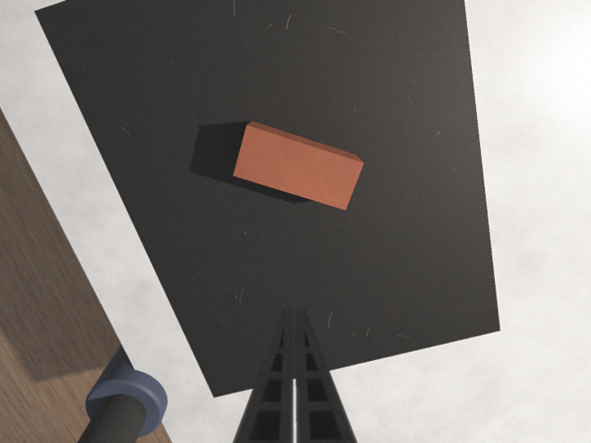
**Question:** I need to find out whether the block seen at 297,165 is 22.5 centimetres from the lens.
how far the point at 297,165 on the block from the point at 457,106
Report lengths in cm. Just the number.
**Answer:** 15.9

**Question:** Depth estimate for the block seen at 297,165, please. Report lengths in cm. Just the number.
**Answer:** 30.9

